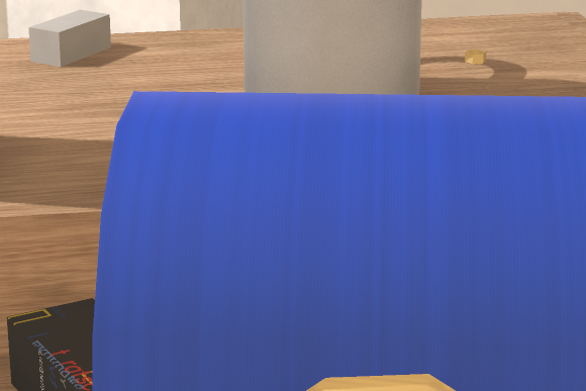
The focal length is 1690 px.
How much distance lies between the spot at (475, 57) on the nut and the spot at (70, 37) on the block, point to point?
Just about 0.205 metres.
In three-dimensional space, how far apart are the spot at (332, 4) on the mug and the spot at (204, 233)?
Around 0.452 metres.
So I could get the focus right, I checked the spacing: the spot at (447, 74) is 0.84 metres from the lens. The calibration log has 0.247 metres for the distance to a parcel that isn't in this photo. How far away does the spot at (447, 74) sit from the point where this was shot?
You said it's 0.84 metres.
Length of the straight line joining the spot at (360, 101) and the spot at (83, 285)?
It comes to 0.647 metres.
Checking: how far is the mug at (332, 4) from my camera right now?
Depth: 0.74 metres.
